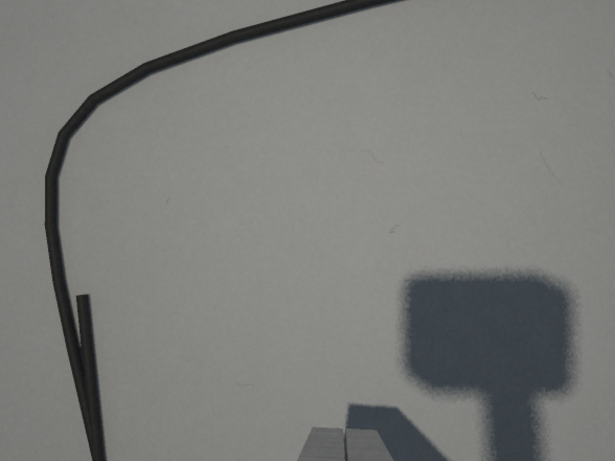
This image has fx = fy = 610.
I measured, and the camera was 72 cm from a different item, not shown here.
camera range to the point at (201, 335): 21 cm
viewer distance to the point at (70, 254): 22 cm
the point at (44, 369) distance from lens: 22 cm
